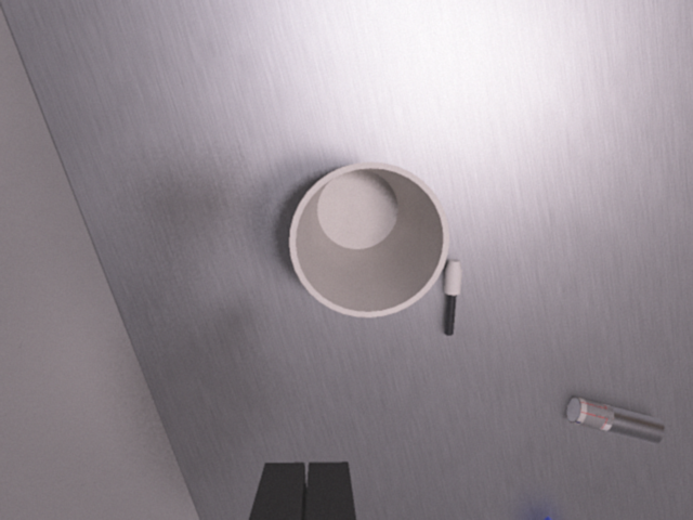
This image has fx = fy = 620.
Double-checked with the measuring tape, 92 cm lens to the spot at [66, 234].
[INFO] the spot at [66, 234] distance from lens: 92 cm.
